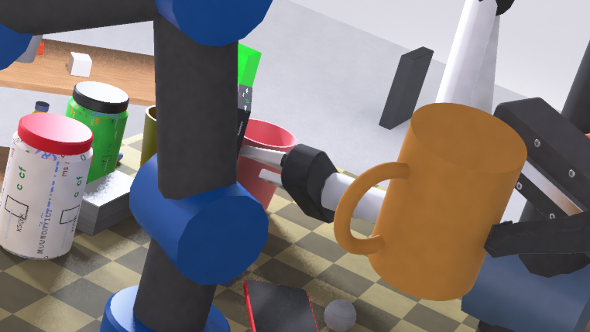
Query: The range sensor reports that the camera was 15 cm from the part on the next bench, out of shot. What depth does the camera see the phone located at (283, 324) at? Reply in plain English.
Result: Roughly 126.5 cm from the viewpoint.
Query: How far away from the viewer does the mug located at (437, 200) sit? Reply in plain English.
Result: Roughly 66.8 cm from the viewpoint.
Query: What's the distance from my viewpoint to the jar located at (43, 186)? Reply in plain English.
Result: Depth: 122.3 cm.
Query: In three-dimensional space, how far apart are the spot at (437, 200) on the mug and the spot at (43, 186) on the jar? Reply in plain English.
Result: They're about 65.2 cm apart.
